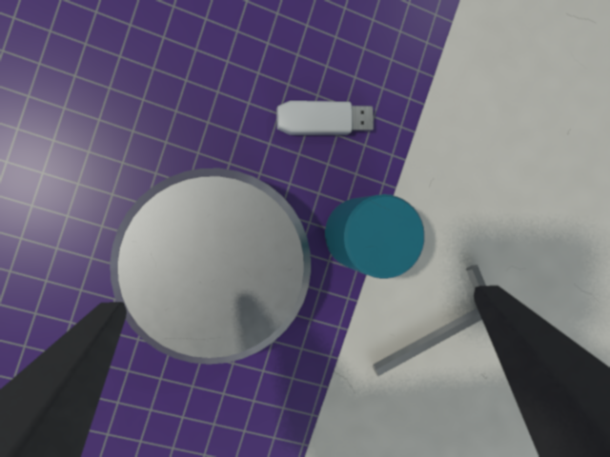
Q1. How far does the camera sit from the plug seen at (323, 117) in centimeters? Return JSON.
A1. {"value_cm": 22.2}

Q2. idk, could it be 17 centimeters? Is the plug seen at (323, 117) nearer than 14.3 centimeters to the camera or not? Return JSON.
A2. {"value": false}

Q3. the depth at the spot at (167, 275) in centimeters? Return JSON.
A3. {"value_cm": 18.6}

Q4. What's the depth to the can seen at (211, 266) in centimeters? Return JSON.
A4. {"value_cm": 18.9}

